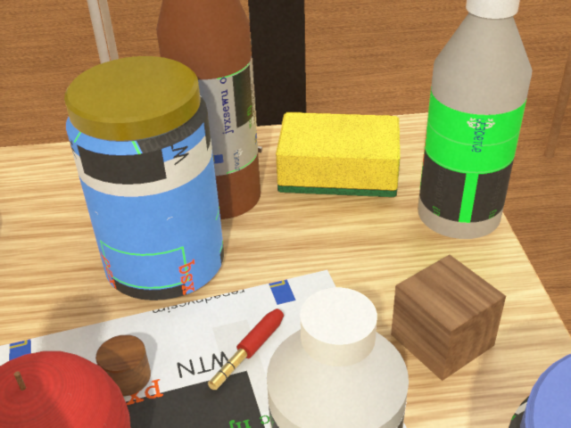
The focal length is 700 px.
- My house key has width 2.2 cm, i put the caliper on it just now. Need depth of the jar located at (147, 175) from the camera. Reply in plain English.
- The jar located at (147, 175) sits about 38.5 cm away.
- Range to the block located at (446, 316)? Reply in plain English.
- Depth: 37.8 cm.
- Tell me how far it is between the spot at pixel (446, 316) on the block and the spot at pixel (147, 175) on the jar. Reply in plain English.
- That's roughly 18 cm.
